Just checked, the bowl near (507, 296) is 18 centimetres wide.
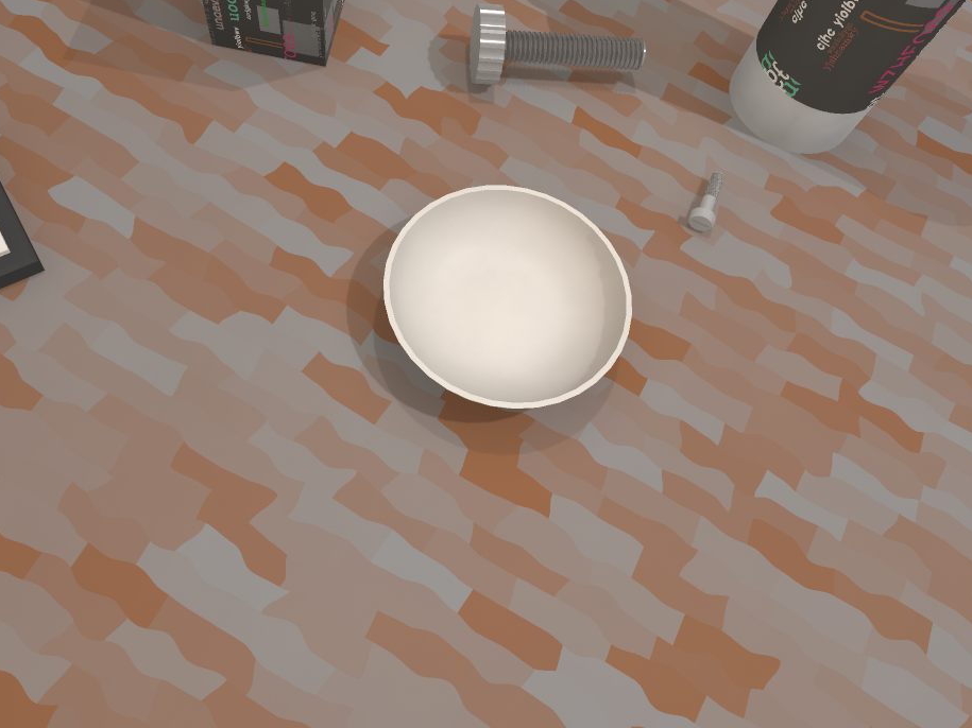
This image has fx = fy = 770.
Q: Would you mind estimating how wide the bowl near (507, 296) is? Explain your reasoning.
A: Real size = 18.0 cm (as stated)
Answer: 18.0 cm
